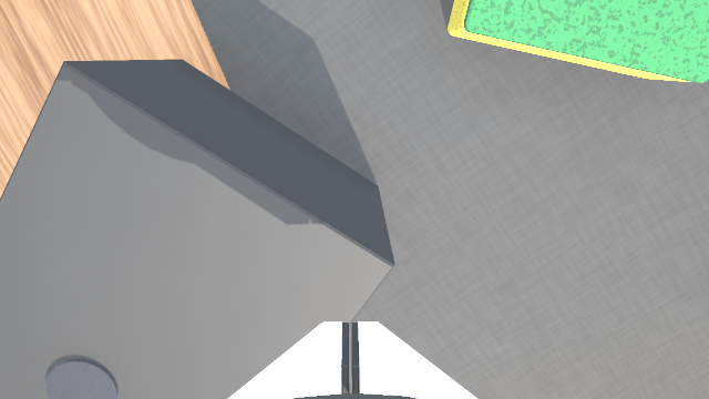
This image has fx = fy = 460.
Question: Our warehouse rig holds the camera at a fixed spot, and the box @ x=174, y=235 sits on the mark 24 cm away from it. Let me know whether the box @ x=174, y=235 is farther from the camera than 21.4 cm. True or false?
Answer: true

